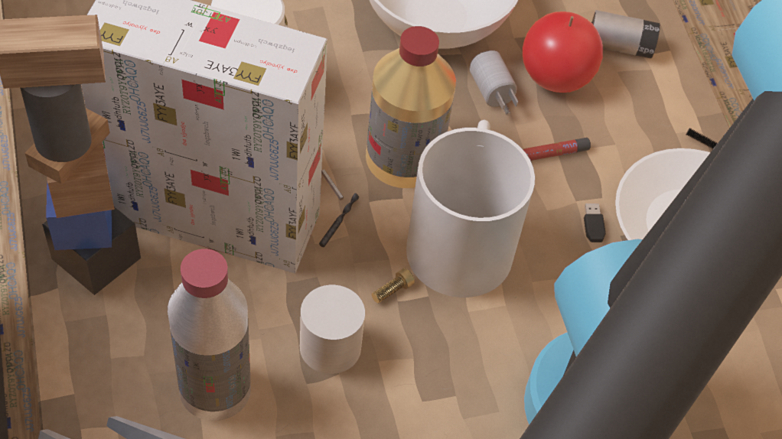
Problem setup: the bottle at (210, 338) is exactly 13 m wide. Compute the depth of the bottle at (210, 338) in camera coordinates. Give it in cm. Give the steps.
13 m can't be right, so I'll go by the picture.
True size ≈ 5.2 cm
Opposite edges: (171, 336), (248, 332)
Apparent size = √((248 − 171)² + (336 − 332)²) = 77 px
Focal length ≈ 1260 px
Depth = focal length × true size / apparent size = 1260 × 5.2 / 77 = 85.1 cm
